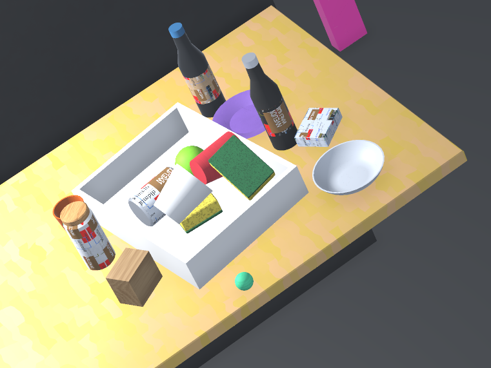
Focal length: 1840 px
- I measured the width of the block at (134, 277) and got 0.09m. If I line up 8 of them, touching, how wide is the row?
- That comes to 0.72m.
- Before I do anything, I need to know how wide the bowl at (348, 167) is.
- 0.14m
